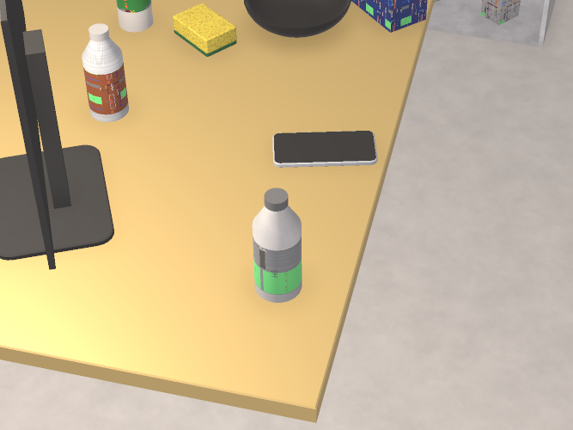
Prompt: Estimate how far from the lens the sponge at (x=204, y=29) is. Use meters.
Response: 2.01 m

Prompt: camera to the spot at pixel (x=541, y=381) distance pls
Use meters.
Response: 2.35 m

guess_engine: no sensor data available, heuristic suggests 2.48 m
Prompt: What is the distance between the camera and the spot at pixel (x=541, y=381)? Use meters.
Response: 2.35 m

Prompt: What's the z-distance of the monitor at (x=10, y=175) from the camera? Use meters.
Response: 1.78 m

